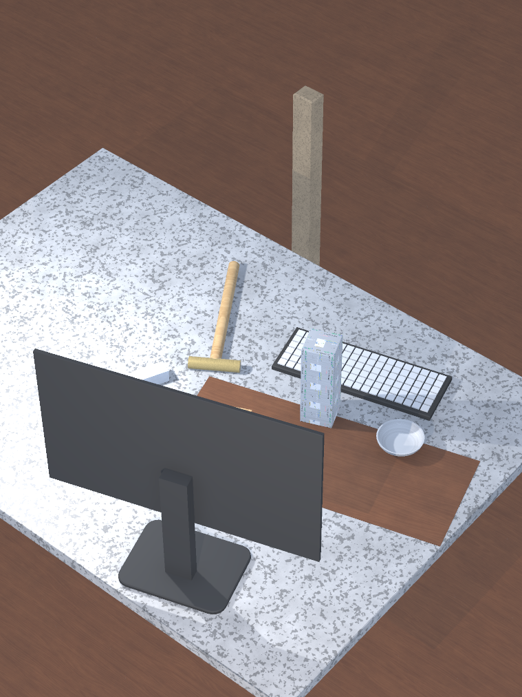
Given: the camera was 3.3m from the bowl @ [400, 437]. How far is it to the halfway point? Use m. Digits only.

1.65

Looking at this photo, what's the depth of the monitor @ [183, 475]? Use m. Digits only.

2.91

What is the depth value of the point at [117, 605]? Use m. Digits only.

4.01

